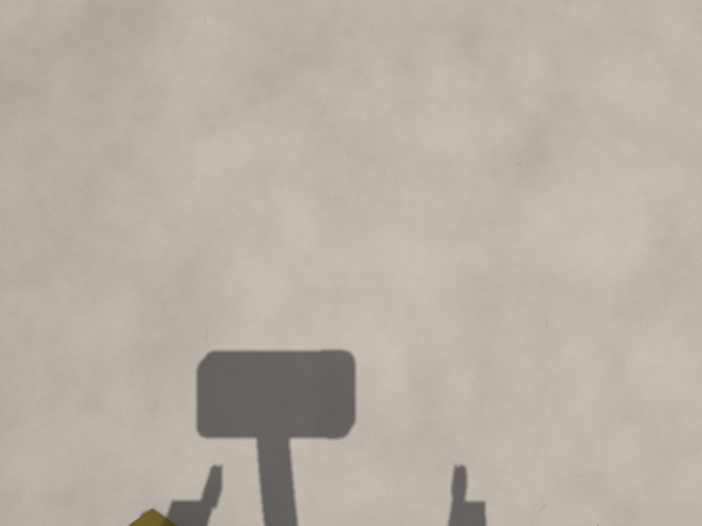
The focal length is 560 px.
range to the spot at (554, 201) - 274 millimetres.
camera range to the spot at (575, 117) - 280 millimetres.
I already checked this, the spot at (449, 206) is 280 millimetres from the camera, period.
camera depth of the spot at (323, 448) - 264 millimetres.
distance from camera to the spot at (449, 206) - 280 millimetres.
